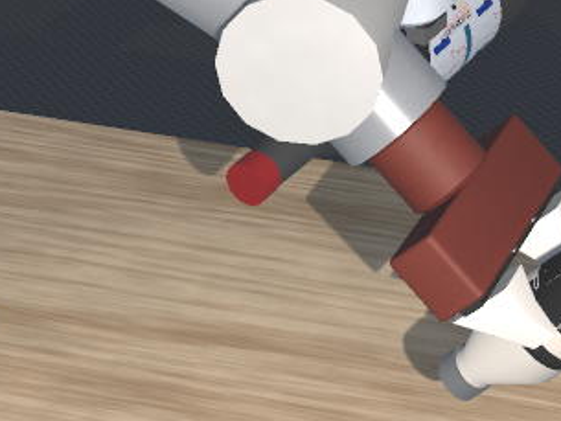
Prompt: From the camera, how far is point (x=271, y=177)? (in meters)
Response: 1.53

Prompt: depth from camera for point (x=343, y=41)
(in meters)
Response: 1.28

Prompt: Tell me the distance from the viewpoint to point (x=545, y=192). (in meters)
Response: 1.38

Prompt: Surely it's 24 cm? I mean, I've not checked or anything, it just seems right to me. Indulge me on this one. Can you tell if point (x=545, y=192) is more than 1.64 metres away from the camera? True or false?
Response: false

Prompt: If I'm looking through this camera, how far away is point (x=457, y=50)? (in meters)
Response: 1.65

